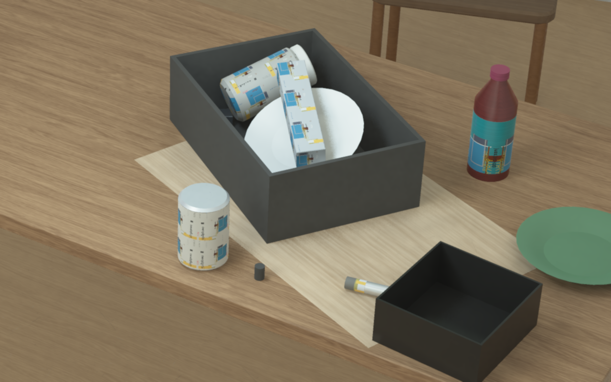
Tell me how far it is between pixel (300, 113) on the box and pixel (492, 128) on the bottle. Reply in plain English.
I get 0.3 m.
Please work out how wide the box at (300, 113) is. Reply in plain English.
About 0.05 m.
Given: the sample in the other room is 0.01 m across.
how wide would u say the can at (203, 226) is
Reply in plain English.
Somewhere near 0.07 m.
